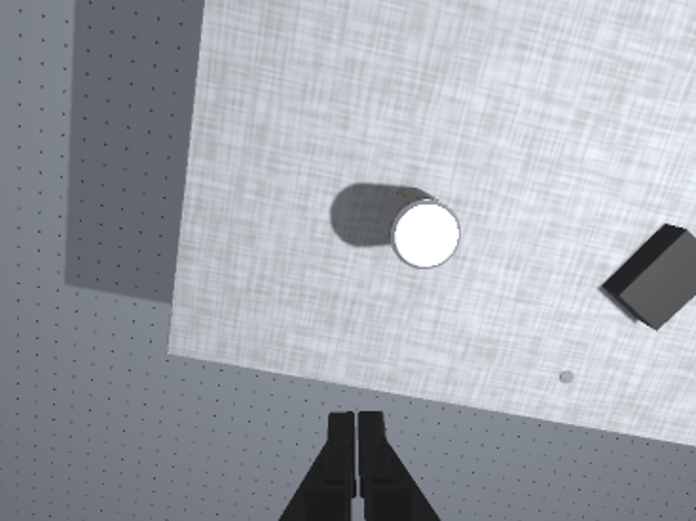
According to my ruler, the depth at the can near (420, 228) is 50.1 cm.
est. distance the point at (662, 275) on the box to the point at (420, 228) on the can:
36.7 cm
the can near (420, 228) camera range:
50.1 cm
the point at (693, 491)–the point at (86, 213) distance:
270.7 cm
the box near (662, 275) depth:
62 cm
